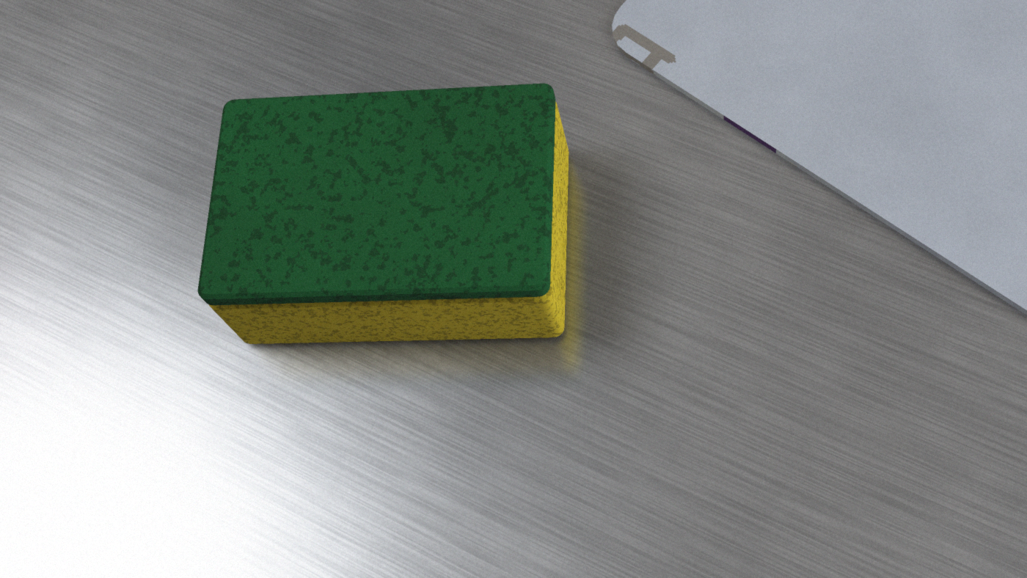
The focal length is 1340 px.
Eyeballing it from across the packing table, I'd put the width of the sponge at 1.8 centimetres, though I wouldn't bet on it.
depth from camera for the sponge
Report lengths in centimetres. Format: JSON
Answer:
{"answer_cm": 33.7}
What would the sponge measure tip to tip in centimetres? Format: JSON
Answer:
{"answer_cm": 9.3}
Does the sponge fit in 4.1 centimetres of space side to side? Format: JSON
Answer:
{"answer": false}
